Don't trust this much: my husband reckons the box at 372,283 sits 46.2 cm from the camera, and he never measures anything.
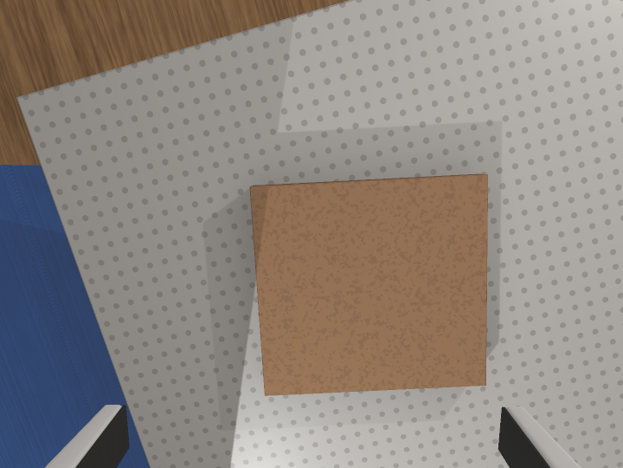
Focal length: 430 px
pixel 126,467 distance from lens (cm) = 82.2
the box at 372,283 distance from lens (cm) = 38.1
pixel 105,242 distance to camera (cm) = 40.2
